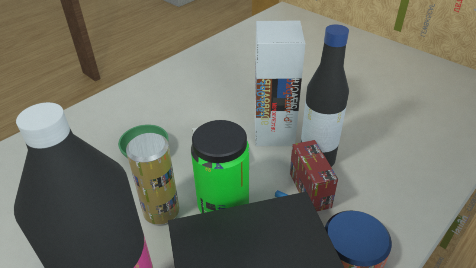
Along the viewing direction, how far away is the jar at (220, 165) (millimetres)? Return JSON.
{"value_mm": 509}

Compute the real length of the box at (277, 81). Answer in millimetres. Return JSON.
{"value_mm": 207}

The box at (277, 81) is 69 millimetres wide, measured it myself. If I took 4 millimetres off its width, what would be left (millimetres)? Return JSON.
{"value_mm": 65}

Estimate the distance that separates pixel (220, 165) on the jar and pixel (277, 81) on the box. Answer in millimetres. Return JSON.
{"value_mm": 180}

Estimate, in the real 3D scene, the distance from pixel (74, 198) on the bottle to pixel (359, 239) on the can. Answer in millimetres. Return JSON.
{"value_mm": 365}

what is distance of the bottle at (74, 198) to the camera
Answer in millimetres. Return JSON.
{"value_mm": 293}

